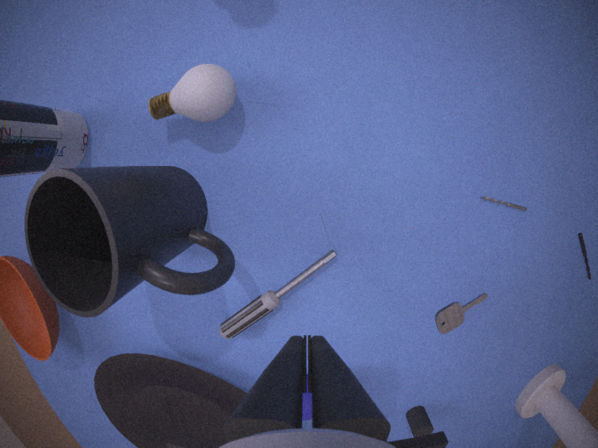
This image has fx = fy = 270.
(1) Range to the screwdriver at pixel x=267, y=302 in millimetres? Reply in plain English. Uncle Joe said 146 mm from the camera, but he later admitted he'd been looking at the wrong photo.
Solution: The camera is 188 mm from the screwdriver at pixel x=267, y=302.
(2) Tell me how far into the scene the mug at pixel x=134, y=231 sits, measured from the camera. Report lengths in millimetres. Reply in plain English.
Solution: It's 97 mm away.
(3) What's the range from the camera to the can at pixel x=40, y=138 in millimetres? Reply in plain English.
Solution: Roughly 120 mm from the viewpoint.
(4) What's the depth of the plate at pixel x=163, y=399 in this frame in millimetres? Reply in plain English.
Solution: Depth: 224 mm.
